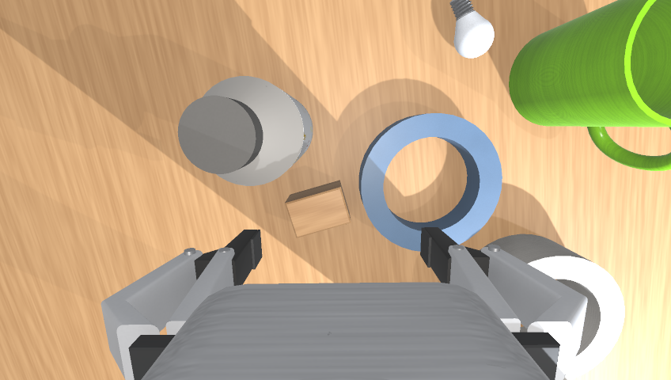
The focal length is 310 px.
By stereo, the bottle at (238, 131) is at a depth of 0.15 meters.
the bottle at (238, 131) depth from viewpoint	0.15 meters
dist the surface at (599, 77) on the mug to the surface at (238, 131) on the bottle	0.24 meters
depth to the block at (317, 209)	0.3 meters
